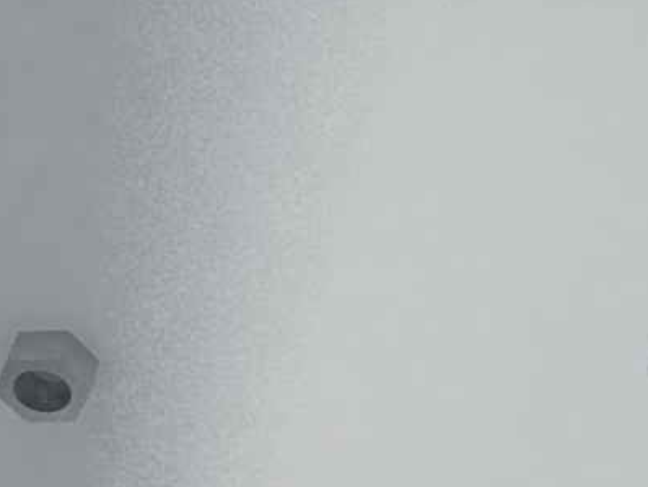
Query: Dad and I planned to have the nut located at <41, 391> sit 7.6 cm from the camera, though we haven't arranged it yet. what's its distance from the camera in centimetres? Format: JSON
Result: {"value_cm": 14}
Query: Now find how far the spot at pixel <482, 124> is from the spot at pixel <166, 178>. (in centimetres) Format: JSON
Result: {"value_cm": 4.2}
